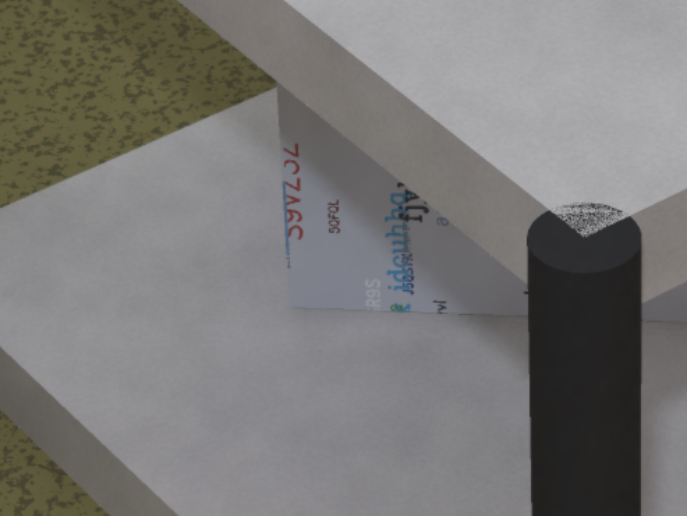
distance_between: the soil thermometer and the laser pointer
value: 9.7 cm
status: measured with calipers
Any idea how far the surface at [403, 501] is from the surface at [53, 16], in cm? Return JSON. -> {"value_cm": 20.4}
